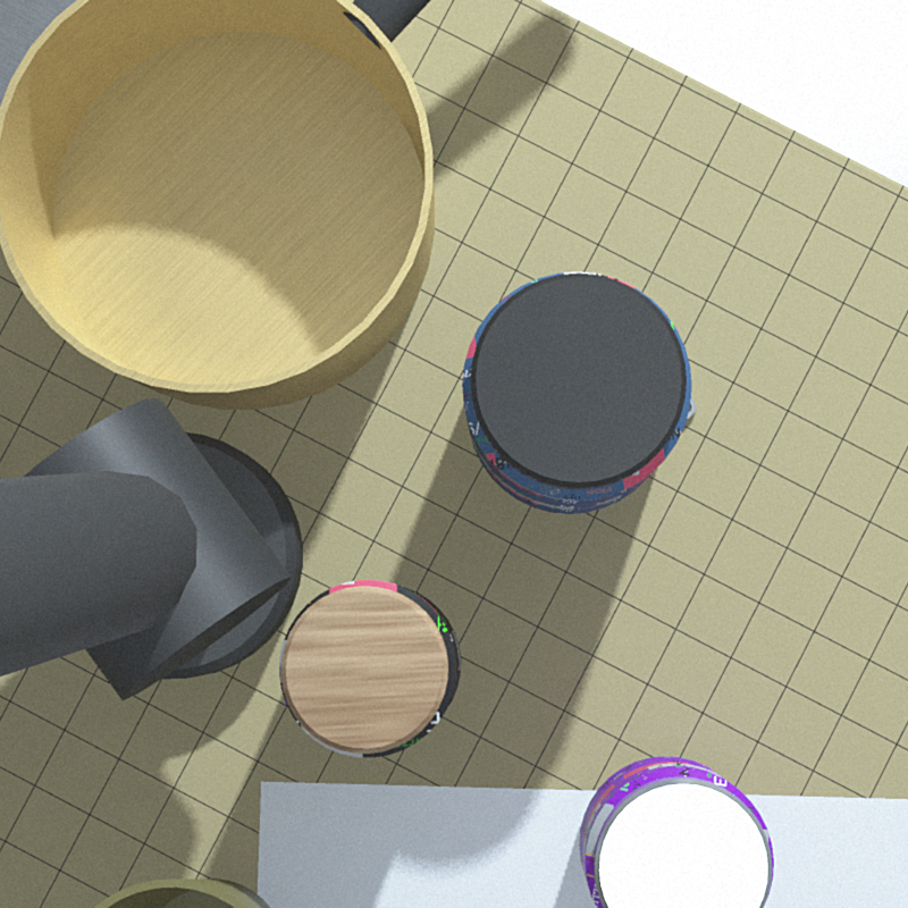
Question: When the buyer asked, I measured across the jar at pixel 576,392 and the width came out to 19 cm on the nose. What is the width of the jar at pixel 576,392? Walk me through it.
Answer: Physical size = 19.0 cm (given)
There's nothing to calculate: the width is 19.0 cm.
